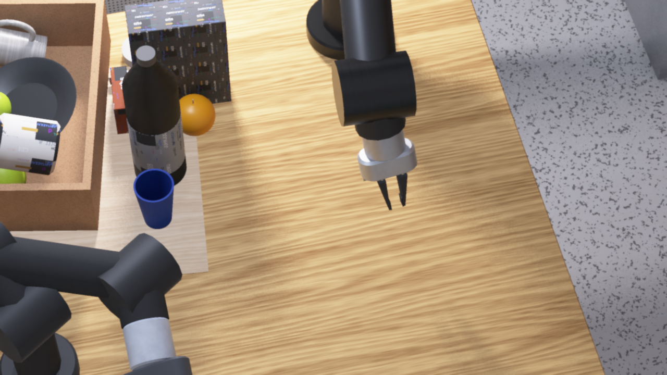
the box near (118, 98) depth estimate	2.93 meters
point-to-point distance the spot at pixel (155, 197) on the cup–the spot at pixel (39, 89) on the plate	0.28 meters
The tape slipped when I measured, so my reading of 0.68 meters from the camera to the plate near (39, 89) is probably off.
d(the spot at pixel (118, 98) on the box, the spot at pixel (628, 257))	1.24 meters
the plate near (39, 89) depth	2.94 meters
